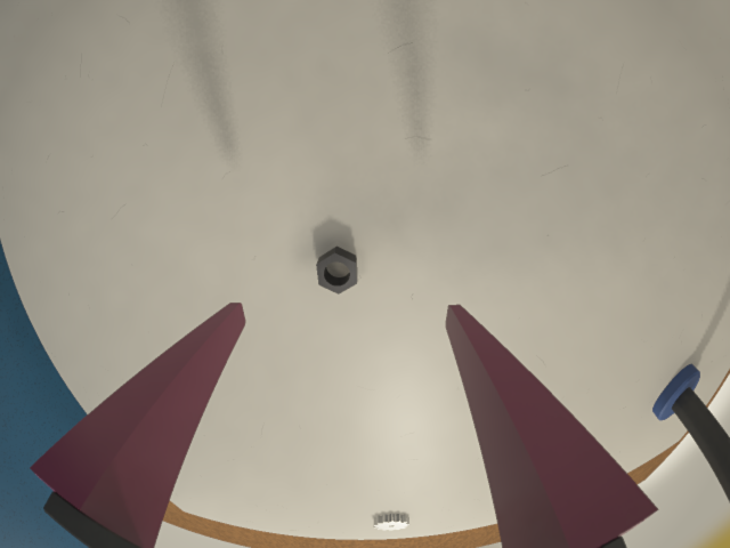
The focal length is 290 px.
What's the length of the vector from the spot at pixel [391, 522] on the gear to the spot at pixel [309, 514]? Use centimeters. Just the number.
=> 11.3
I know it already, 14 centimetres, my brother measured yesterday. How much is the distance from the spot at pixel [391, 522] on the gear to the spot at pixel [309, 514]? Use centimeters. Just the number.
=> 14
